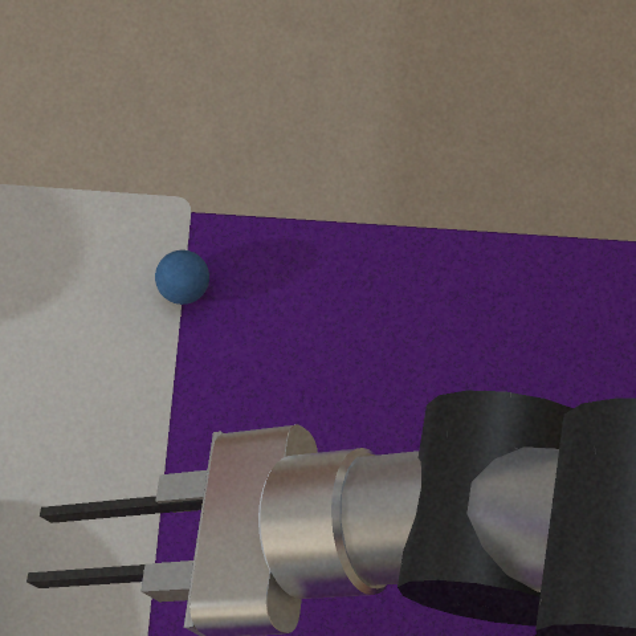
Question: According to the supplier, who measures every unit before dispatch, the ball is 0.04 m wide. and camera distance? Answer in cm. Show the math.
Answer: Actual span = 4.0 cm (from the question)
Edge pixels: (155, 277), (208, 277)
Apparent span = 208 - 155 = 53 px
Focal length ≈ 1670 px
Depth = focal length · actual span / apparent span = 1670 · 4.0 / 53 = 126.0 cm
